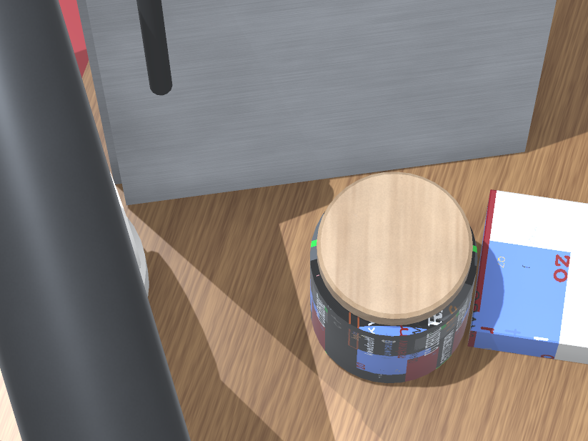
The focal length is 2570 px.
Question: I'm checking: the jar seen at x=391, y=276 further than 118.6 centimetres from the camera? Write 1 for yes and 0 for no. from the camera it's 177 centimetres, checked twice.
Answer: 1

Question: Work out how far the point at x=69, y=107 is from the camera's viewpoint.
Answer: About 121.9 centimetres.

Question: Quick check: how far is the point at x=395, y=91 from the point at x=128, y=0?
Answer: About 26.9 centimetres.

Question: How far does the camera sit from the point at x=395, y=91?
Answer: About 181.1 centimetres.

